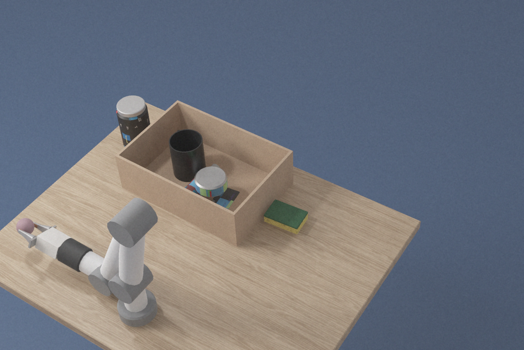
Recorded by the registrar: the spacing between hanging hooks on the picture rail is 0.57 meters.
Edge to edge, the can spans 0.08 meters.
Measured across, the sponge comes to 0.07 meters.
